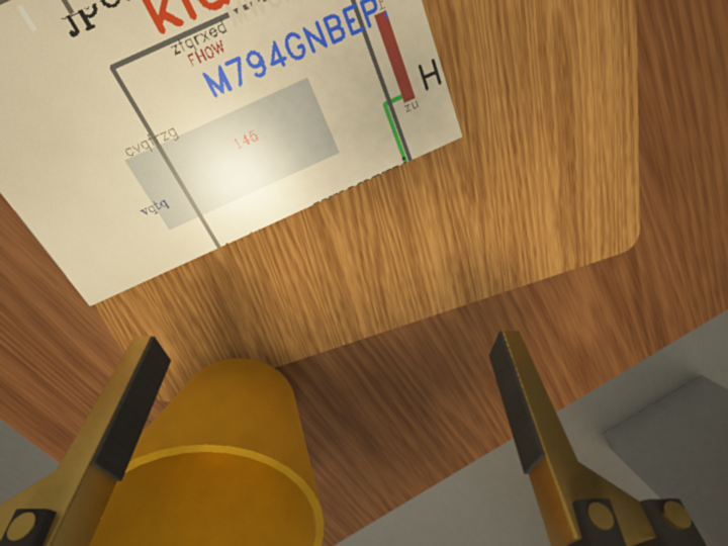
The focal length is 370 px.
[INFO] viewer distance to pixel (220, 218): 14.7 centimetres
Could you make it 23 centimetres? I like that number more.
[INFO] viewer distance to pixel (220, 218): 14.7 centimetres
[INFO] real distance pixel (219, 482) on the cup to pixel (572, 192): 24.2 centimetres
